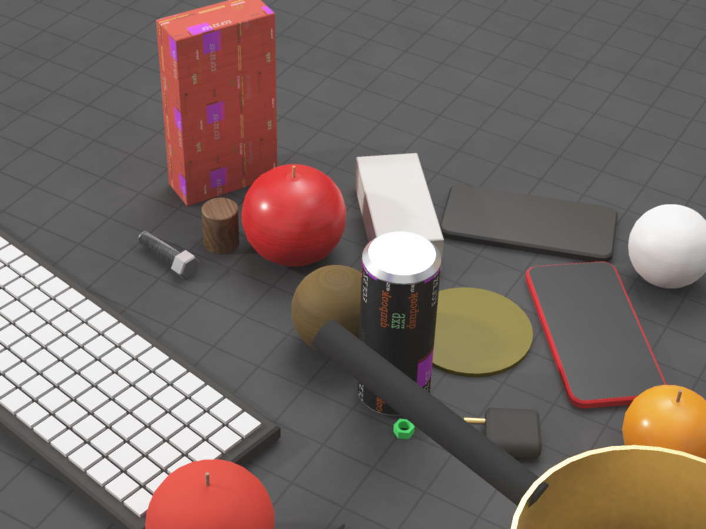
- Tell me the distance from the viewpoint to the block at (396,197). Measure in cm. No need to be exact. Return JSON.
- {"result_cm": 112}
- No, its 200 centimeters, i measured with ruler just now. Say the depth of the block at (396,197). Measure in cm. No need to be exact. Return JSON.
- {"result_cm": 200}
